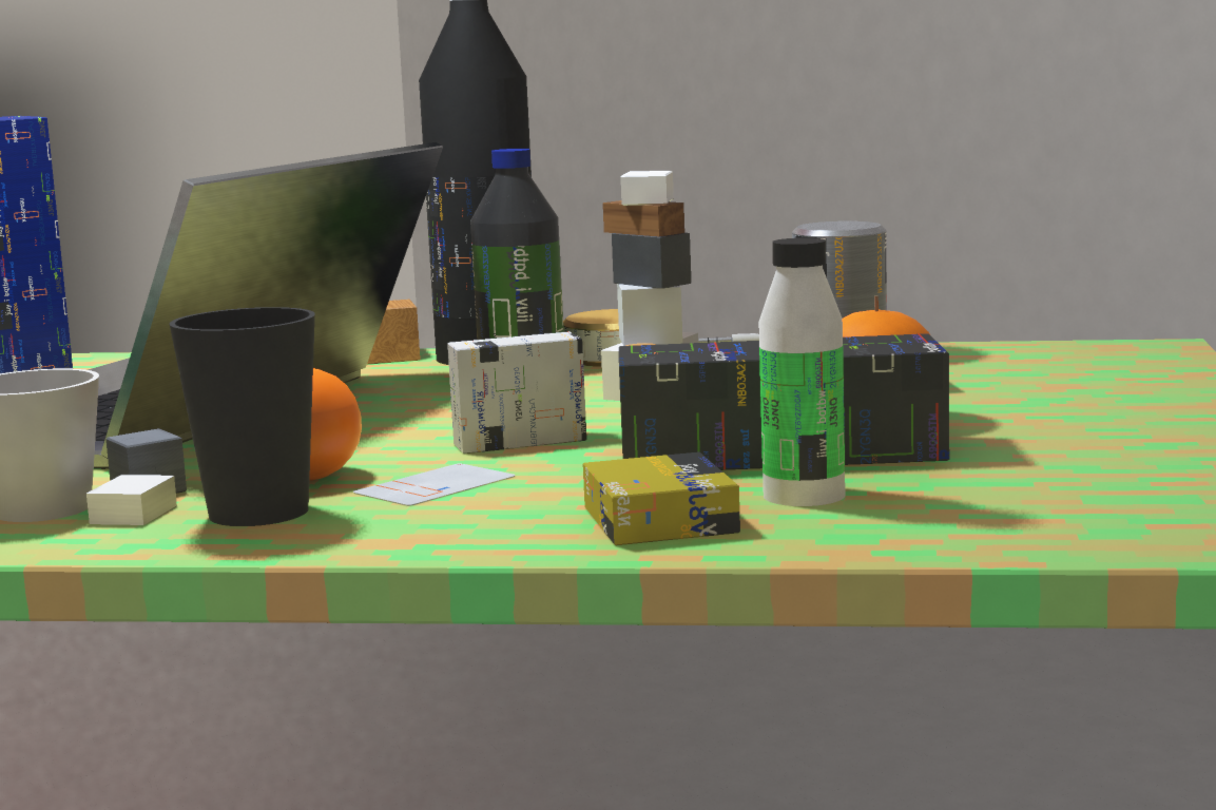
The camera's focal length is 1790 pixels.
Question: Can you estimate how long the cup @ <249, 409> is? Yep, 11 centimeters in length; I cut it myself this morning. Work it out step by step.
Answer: Actual span ≈ 11.0 cm (as stated)
Answer: 11.0 cm
